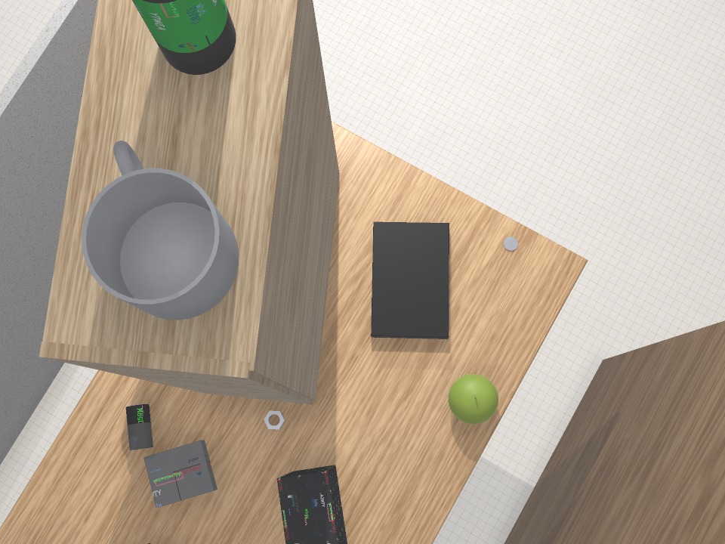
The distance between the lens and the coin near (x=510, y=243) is 50in.
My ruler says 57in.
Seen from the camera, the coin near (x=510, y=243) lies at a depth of 57in.
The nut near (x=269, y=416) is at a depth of 55in.
